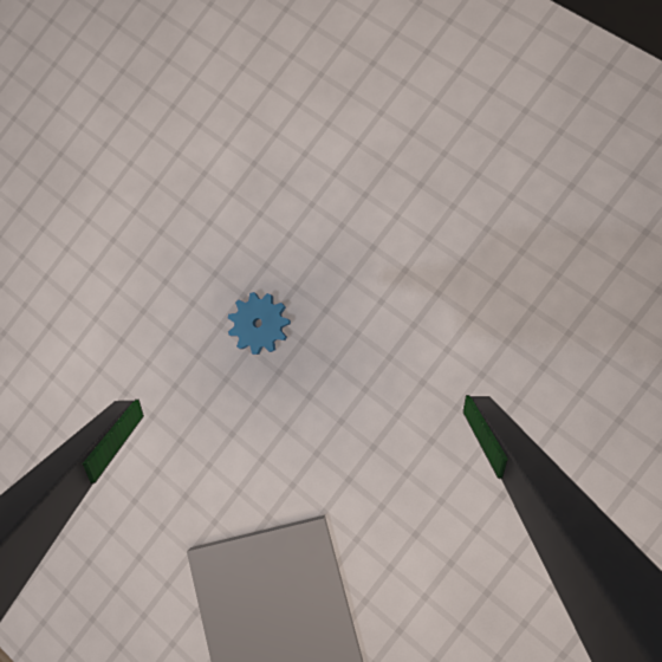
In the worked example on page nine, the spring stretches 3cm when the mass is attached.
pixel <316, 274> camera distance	28cm
